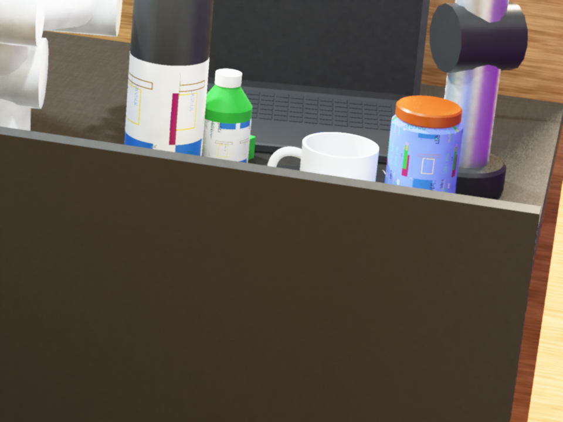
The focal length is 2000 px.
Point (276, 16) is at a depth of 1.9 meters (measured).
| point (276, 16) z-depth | 1.9 meters |
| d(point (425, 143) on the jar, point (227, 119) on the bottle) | 0.18 meters |
